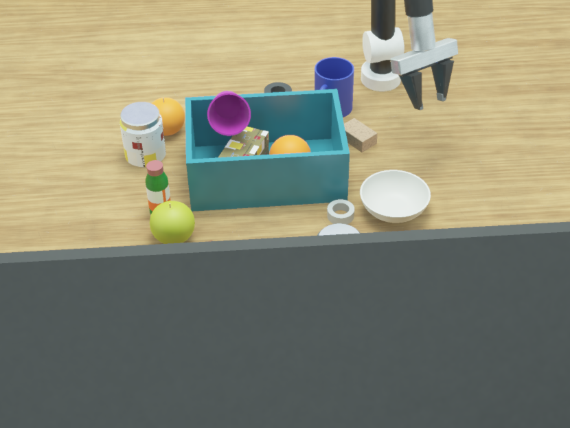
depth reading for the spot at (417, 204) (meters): 1.92
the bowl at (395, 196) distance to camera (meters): 1.95
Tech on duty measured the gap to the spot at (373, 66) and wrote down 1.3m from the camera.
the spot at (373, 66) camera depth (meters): 1.3
